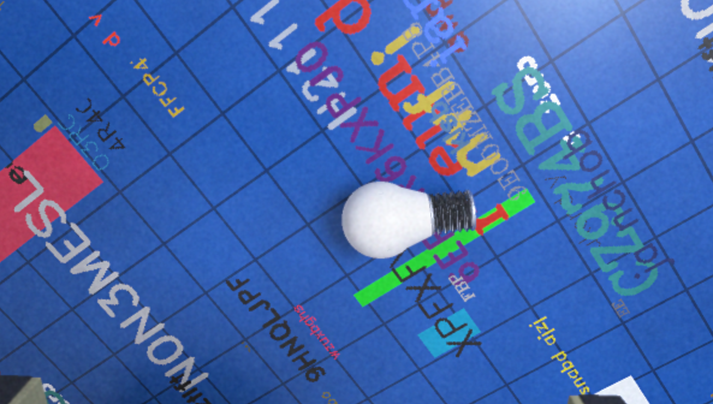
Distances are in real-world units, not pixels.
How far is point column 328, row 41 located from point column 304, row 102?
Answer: Straight-line distance, point column 328, row 41 to point column 304, row 102: 2.6 cm.
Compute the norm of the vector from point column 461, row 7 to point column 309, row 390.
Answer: Measured in 3D, the distance from point column 461, row 7 to point column 309, row 390 is 18.4 cm.
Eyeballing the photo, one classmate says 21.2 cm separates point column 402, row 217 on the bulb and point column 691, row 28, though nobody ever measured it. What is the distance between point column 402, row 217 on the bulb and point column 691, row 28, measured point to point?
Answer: The Euclidean distance from point column 402, row 217 on the bulb to point column 691, row 28 measures 13 cm.
